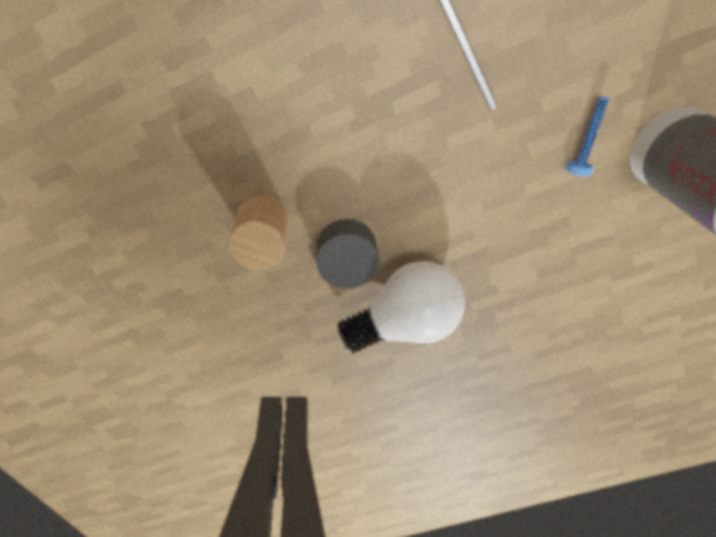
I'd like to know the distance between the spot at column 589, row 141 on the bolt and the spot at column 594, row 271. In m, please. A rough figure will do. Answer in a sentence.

A straight line from the spot at column 589, row 141 on the bolt to the spot at column 594, row 271 would be 0.1m long.

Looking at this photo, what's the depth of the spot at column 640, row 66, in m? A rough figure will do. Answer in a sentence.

Relative to the camera, the spot at column 640, row 66 sits at a depth of 0.3m.

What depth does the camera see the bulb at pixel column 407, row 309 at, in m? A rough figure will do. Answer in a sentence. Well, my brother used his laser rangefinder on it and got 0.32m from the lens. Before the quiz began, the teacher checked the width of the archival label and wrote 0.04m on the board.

The depth of the bulb at pixel column 407, row 309 is 0.32m.

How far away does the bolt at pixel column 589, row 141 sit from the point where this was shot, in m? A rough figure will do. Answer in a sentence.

The camera sees the bolt at pixel column 589, row 141 at a depth of 0.31m.

